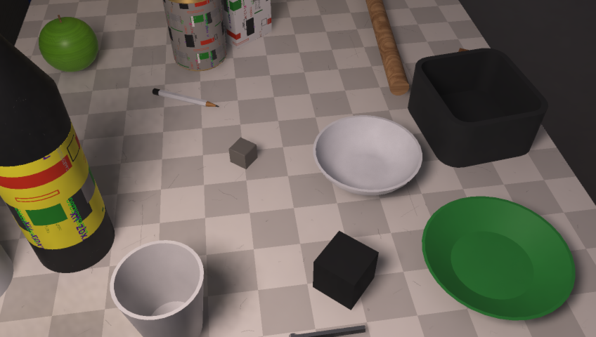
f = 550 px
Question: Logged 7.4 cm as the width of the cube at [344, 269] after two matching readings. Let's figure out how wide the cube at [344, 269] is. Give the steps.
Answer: Real span ≈ 7.4 cm (given)
So the width is 7.4 cm.
